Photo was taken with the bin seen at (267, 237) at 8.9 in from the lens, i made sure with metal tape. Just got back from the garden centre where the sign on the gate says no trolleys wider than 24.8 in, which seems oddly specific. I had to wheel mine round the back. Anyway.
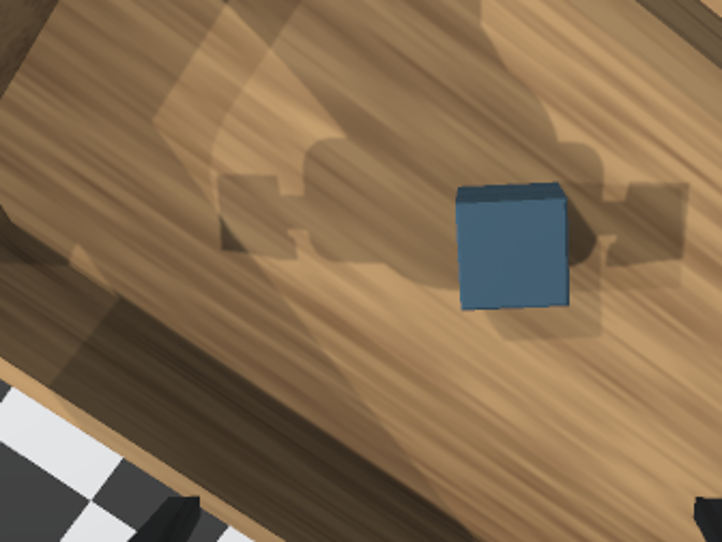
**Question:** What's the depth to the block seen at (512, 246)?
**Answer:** Approximately 7.6 in.

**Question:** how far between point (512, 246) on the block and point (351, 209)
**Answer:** Approximately 1.9 in.

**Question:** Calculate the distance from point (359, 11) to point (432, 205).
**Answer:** Approximately 2 in.

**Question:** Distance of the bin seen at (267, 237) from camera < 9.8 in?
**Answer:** Yes.

